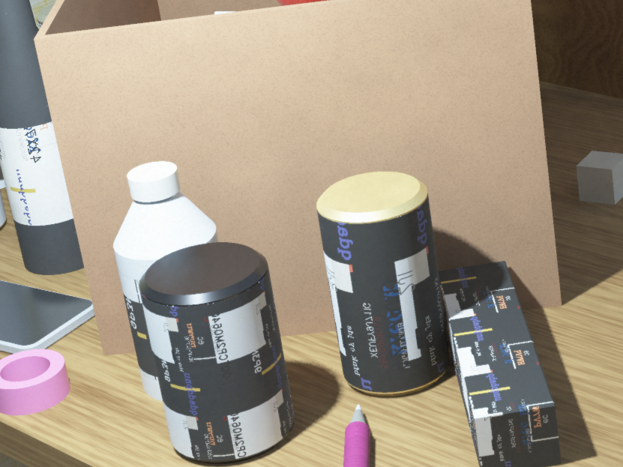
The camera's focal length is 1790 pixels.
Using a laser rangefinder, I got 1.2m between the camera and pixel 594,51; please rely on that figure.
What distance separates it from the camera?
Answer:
1.2m from the camera.
